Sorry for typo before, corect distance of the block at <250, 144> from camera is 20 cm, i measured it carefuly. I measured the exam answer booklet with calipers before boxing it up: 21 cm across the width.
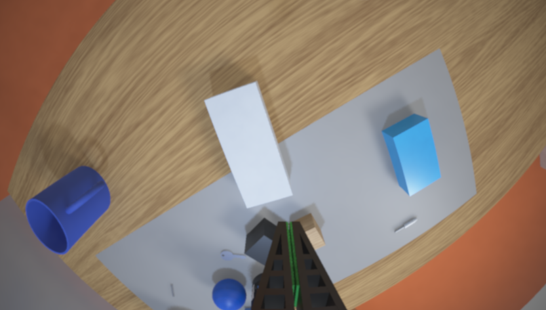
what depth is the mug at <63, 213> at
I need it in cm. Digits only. 17
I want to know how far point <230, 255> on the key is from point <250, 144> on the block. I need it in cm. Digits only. 15
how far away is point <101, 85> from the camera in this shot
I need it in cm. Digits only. 20.9
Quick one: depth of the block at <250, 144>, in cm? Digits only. 20
